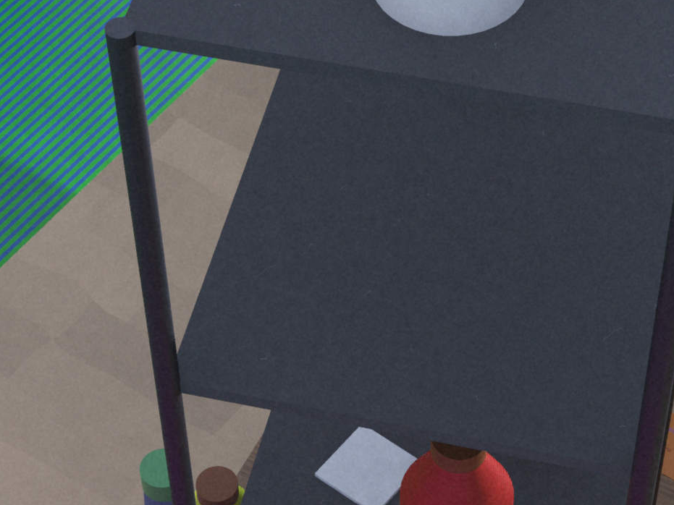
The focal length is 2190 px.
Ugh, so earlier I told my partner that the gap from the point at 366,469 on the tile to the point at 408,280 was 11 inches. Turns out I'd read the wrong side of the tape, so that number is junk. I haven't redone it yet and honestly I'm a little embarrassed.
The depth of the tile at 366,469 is 54 inches.
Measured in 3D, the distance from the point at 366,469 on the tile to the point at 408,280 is 10 inches.
